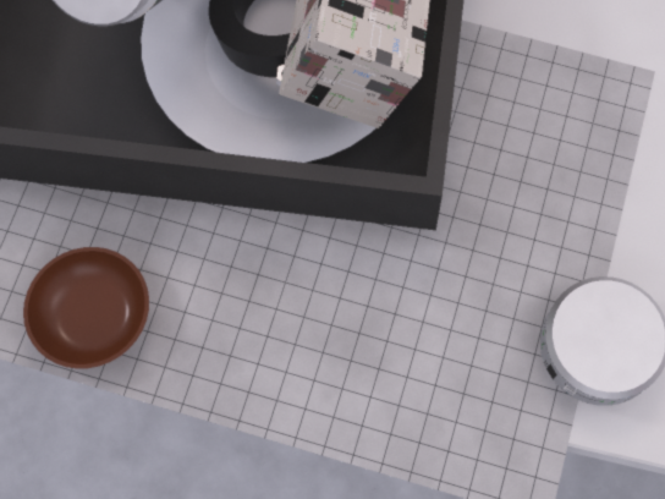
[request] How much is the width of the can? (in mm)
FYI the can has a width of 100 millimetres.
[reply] 100
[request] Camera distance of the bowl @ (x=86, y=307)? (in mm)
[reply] 888
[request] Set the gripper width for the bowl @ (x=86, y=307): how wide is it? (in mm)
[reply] 96
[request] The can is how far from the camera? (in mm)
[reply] 850
